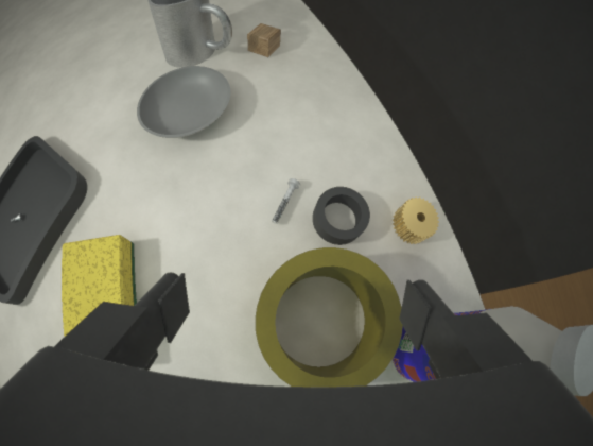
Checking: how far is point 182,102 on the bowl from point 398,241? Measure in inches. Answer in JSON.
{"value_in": 10.4}
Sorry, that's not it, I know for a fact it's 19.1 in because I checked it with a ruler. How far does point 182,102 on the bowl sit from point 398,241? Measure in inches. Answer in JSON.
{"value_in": 19.1}
